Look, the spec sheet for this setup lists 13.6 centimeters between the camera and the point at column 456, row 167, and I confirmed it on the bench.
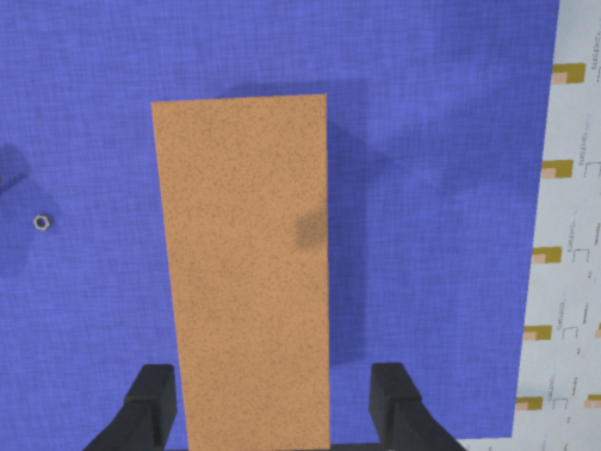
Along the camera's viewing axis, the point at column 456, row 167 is 13.6 centimeters out.
